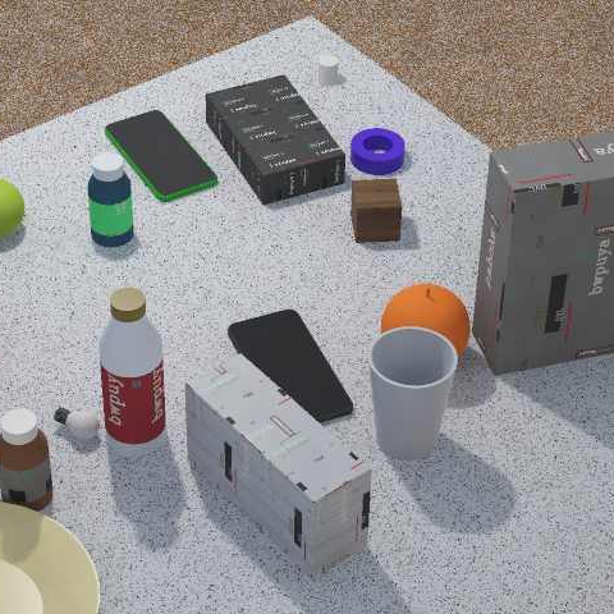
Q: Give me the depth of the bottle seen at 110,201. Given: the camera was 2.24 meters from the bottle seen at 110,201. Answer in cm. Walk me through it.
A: Depth = 224.0 cm (given)
There's nothing to calculate: the depth is 224.0 cm.
